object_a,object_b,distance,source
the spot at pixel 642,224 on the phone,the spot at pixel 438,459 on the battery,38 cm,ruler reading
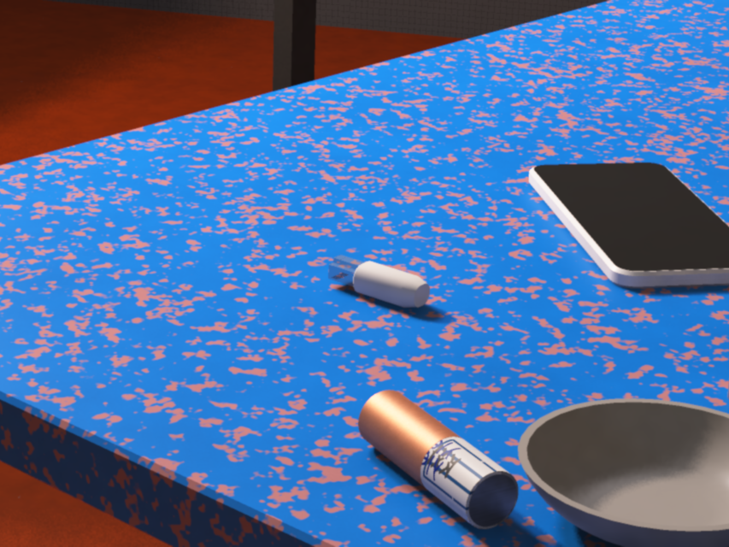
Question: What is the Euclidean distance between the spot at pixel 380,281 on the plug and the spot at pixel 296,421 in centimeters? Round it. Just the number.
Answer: 16

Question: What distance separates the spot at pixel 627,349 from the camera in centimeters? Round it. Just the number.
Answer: 98

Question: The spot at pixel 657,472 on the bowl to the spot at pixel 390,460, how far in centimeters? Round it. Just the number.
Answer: 12

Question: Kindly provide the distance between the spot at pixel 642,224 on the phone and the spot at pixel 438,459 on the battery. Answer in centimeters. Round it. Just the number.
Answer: 38

